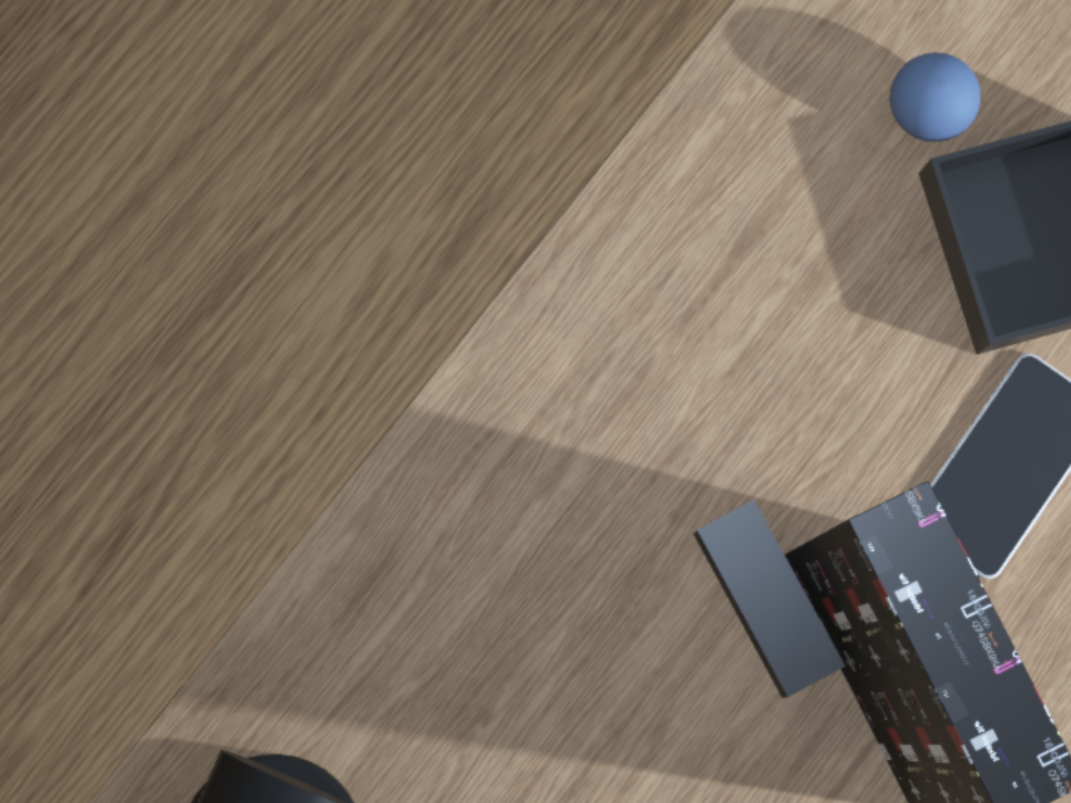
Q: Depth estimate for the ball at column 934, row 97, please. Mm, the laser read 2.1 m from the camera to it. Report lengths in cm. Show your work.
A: Depth = 210.0 cm (as stated)
Answer: 210.0 cm
